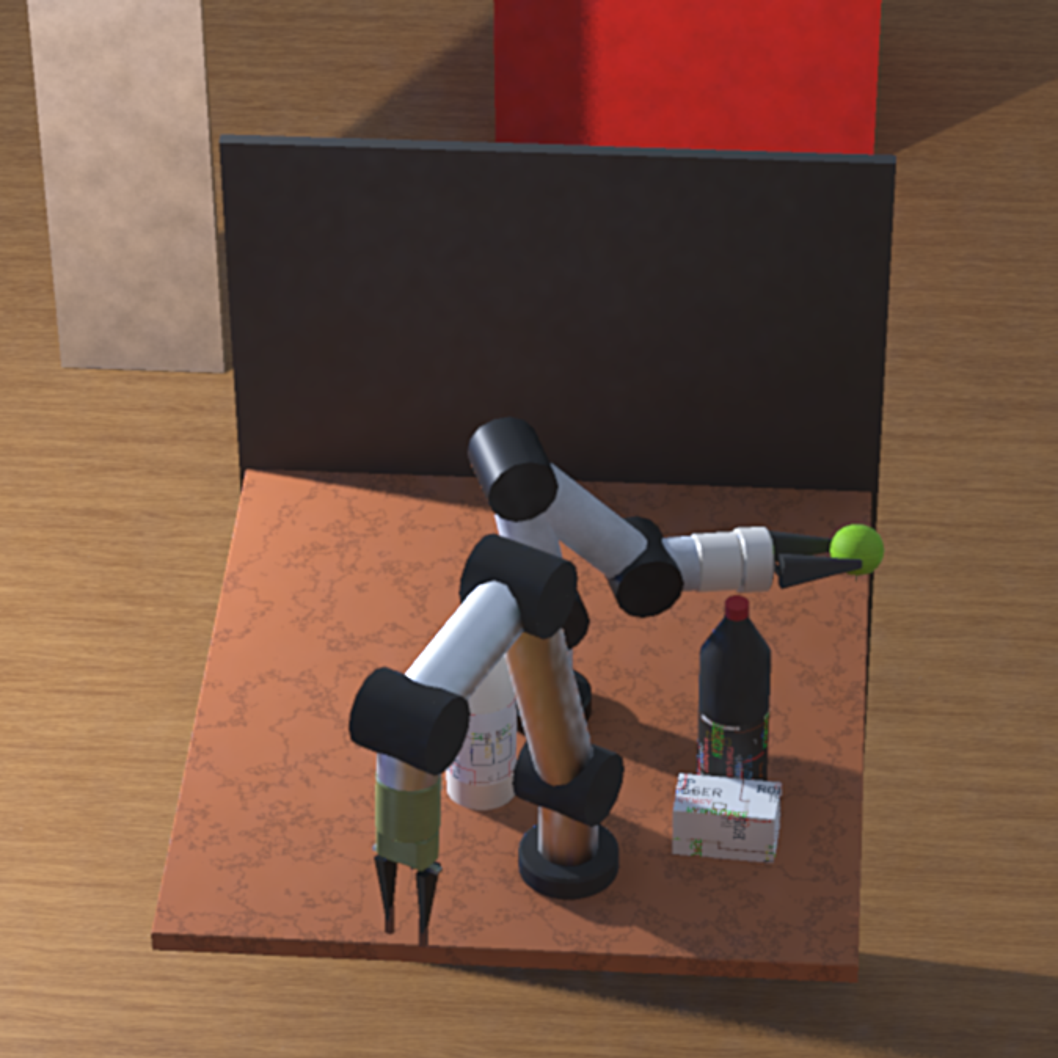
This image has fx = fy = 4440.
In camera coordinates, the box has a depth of 5.42m.
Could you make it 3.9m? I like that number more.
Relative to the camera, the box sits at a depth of 5.42m.
